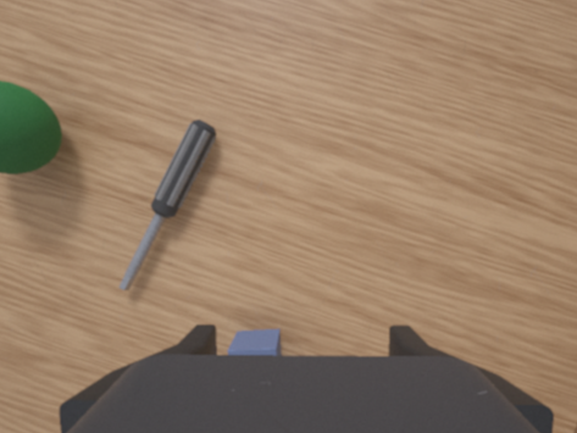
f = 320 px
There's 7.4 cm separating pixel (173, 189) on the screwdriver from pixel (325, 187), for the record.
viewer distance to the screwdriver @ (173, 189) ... 15.7 cm
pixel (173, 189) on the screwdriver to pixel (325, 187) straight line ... 7.4 cm
